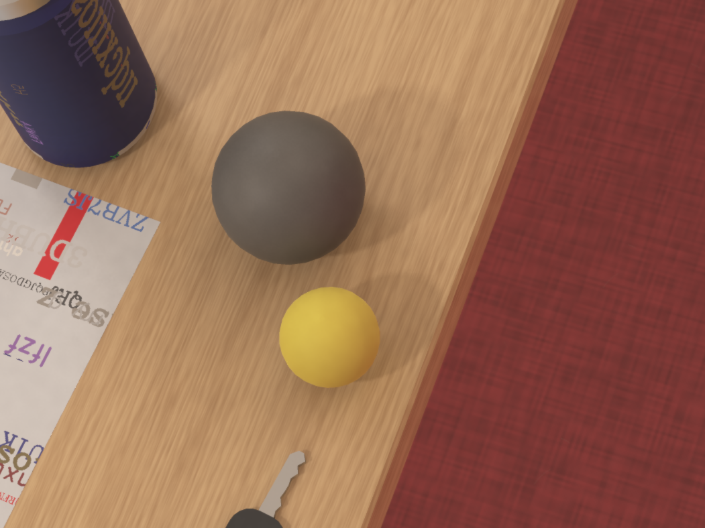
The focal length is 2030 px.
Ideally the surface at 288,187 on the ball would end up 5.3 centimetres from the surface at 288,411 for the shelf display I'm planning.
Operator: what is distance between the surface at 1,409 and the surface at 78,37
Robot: 17.2 centimetres.
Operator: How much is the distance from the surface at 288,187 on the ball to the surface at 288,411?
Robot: 10 centimetres.
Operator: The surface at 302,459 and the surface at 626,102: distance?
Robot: 113.8 centimetres.
